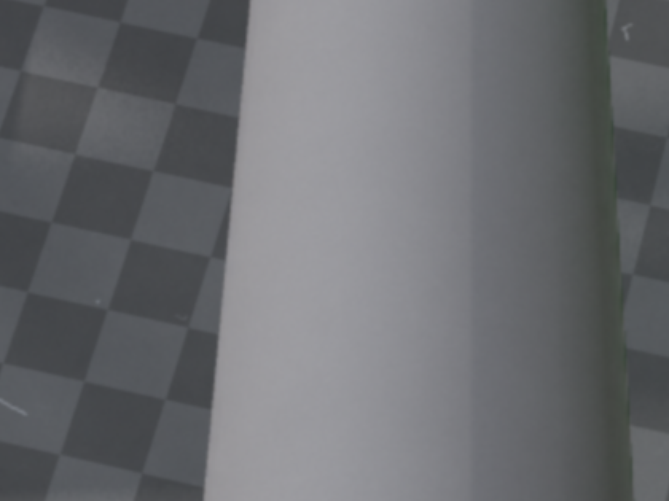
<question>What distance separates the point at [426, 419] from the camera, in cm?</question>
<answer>41.1 cm</answer>
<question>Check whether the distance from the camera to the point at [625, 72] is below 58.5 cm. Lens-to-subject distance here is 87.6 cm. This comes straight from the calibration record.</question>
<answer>No</answer>
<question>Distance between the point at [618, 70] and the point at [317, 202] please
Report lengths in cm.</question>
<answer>42.8 cm</answer>
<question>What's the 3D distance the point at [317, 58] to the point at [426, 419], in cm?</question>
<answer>8.4 cm</answer>
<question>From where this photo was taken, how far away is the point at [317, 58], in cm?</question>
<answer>48.4 cm</answer>
